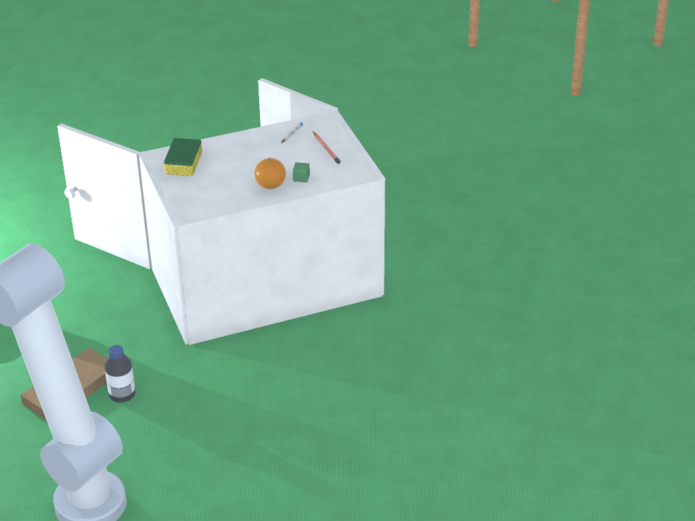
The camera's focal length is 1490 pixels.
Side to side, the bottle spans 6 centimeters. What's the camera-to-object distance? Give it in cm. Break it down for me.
Physical size = 6.0 cm (as stated)
Endpoints: (105, 375), (132, 371)
Apparent size = √((132 - 105)² + (375 - 371)²) = 27 px
Depth = focal length × physical size / apparent size = 1490 × 6.0 / 27 = 331.1 cm
